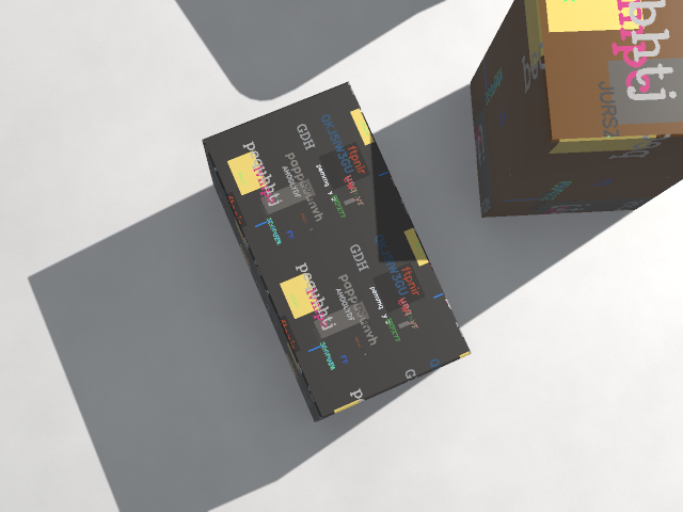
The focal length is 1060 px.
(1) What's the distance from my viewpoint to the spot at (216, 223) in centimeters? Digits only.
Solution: 50.5
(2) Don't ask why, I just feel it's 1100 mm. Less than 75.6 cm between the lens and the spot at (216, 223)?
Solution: yep
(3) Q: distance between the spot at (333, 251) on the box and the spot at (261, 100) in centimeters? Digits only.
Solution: 12.1
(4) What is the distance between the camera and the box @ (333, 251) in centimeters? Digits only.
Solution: 42.7
